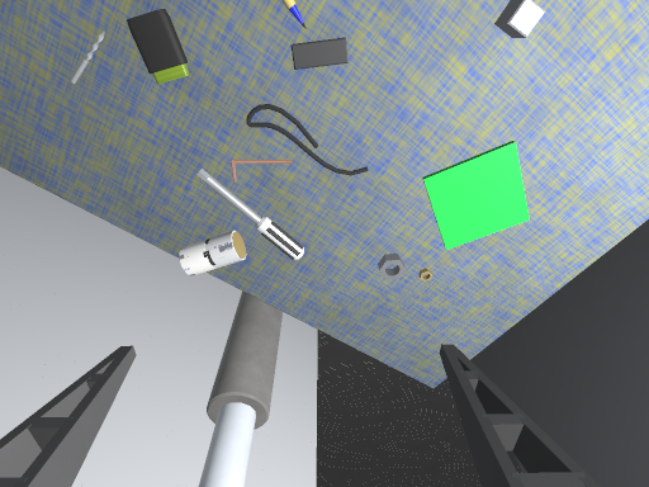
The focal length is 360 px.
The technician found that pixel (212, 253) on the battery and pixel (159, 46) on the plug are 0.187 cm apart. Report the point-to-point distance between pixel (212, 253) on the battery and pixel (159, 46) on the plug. That 0.187 cm doesn't fit this picture. I'd estimate 0.187m.
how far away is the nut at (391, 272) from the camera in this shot 0.413m.
